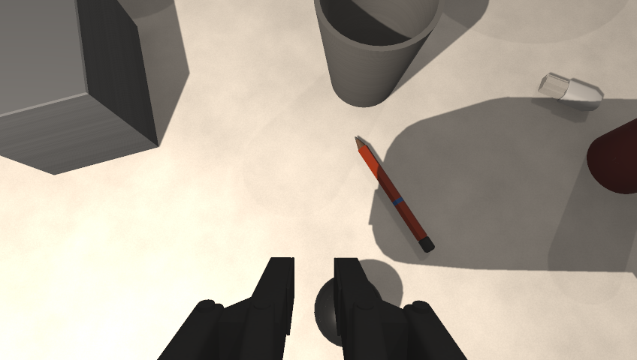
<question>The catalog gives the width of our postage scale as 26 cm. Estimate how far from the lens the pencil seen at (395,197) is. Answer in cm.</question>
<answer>Around 23.3 cm.</answer>
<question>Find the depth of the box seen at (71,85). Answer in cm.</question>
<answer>Looks like 17.8 cm.</answer>
